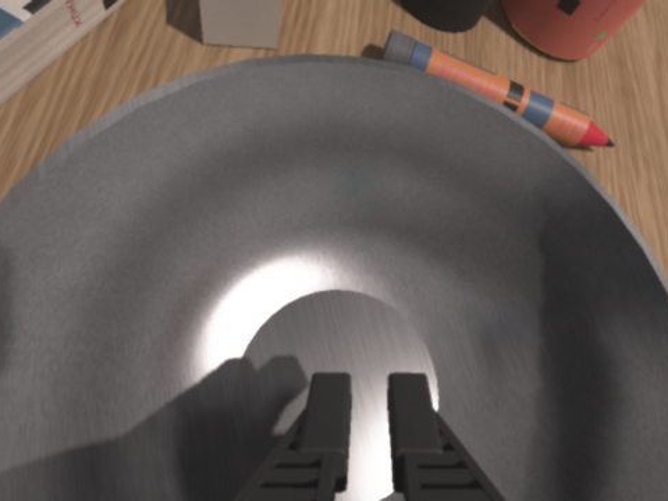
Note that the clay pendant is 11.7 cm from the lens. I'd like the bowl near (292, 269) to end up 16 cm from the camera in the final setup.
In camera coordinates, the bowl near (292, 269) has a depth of 16.2 cm.
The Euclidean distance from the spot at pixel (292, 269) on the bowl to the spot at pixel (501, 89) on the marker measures 13.6 cm.
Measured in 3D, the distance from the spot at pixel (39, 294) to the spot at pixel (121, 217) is 2.7 cm.
